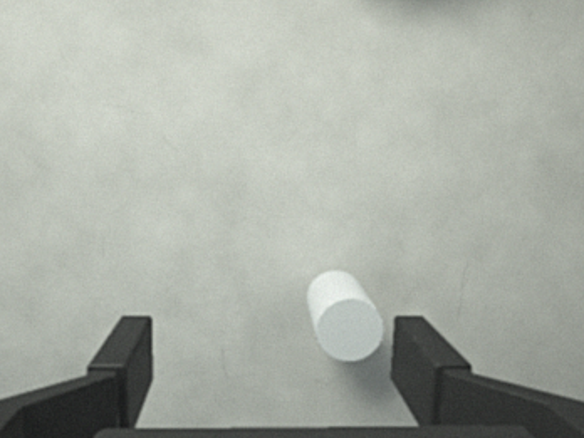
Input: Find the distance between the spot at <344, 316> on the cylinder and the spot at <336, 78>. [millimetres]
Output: 159mm
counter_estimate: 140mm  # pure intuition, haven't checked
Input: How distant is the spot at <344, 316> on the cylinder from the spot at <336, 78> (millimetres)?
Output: 159mm
